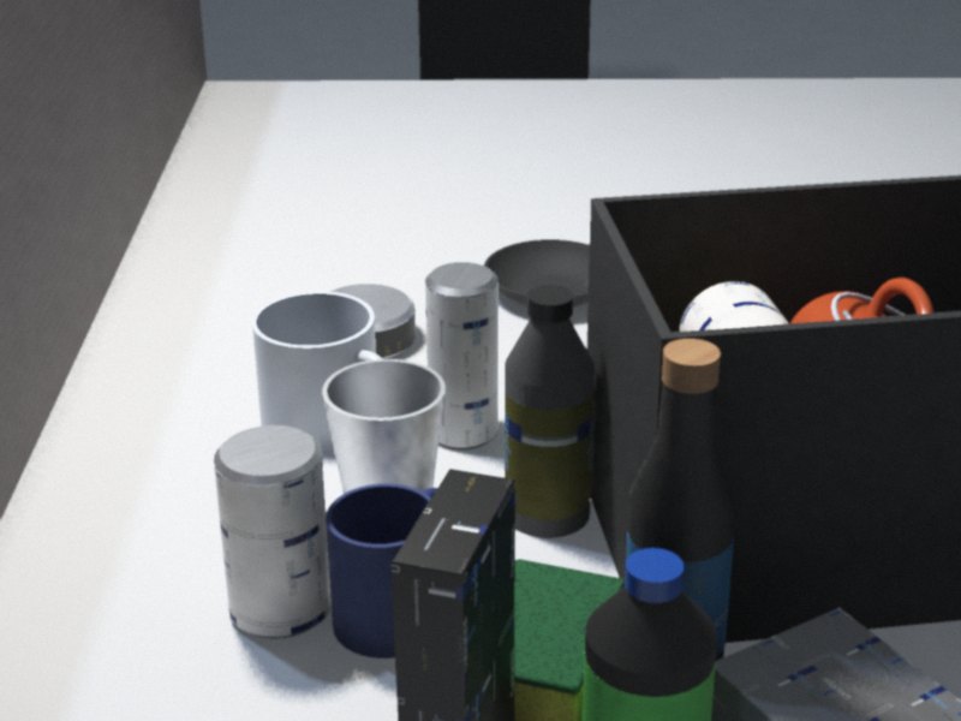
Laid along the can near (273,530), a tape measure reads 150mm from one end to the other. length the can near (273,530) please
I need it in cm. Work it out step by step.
Physical size ≈ 15.0 cm (as stated)
So the length is 15.0 cm.
